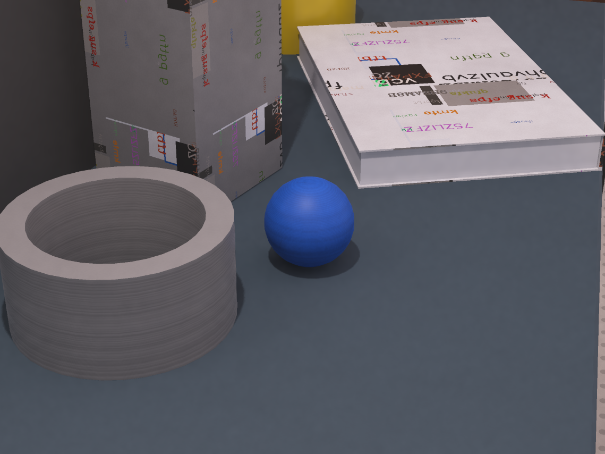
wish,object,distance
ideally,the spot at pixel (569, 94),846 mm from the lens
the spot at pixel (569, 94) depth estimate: 714 mm
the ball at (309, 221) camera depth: 496 mm
